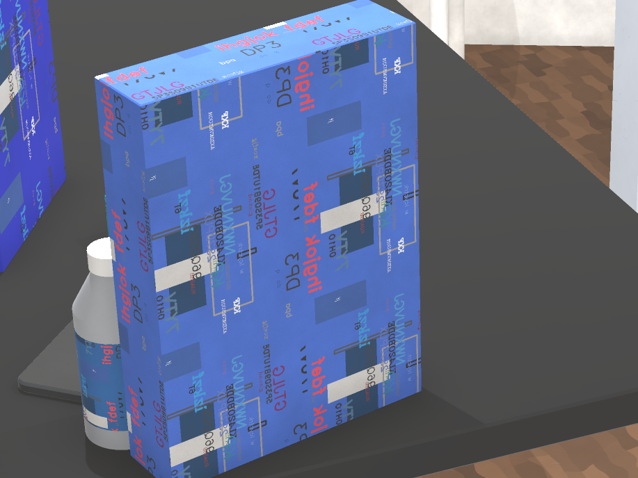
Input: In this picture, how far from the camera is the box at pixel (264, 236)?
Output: 1.29 m
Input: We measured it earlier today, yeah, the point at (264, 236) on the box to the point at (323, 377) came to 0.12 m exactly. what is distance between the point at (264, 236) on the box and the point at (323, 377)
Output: 0.12 m
